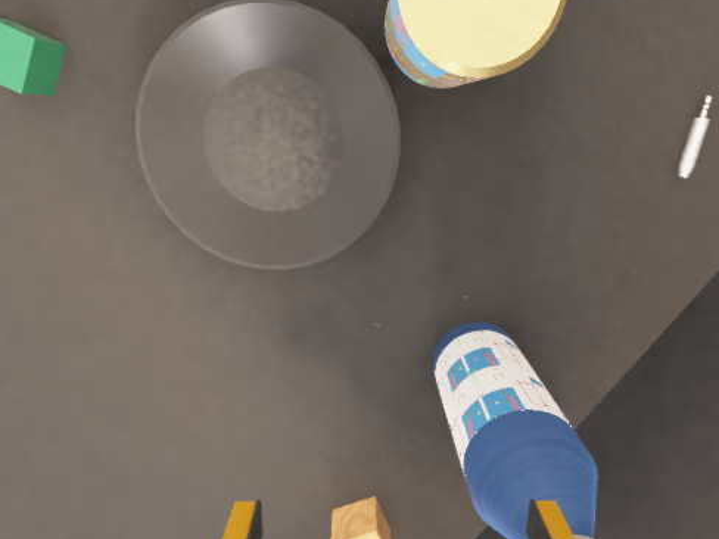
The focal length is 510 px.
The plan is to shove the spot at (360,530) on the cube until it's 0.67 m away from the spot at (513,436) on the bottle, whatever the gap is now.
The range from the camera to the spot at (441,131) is 0.34 m.
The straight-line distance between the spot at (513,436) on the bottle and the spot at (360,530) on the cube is 0.21 m.
